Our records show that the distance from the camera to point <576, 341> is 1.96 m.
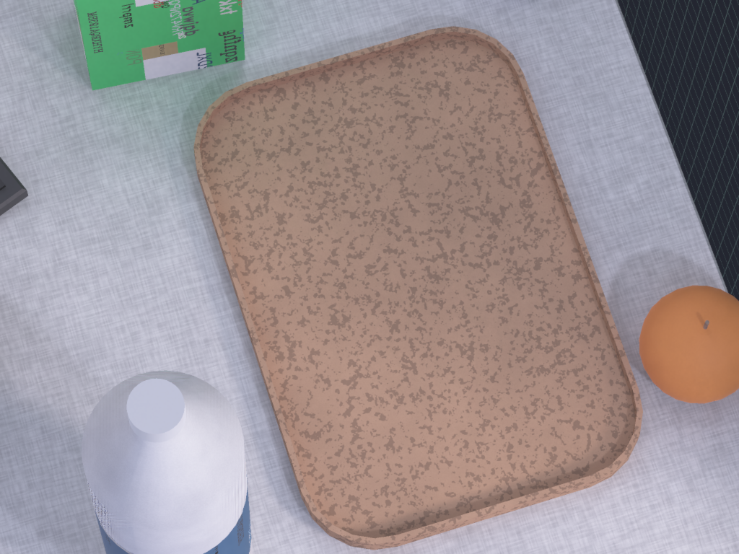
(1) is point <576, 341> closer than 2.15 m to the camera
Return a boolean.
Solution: true
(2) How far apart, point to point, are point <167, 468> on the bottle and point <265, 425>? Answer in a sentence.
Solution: It comes to 0.3 m.
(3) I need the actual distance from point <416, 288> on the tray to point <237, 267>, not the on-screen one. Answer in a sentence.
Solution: It comes to 0.12 m.
